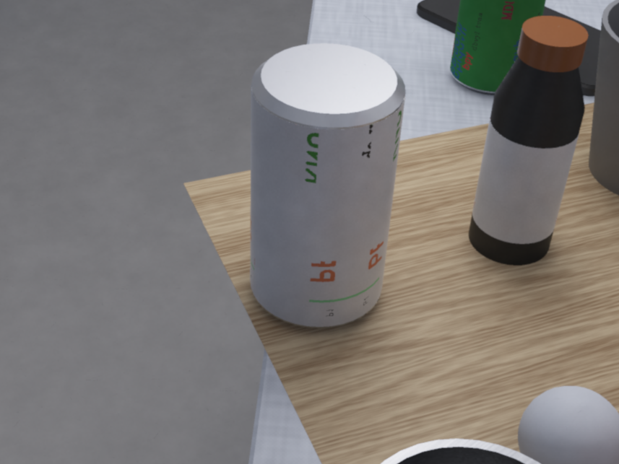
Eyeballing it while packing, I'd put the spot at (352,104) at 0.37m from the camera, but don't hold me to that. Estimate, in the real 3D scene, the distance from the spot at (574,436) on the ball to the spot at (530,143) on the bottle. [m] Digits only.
0.149
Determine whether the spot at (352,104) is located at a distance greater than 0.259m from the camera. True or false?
true
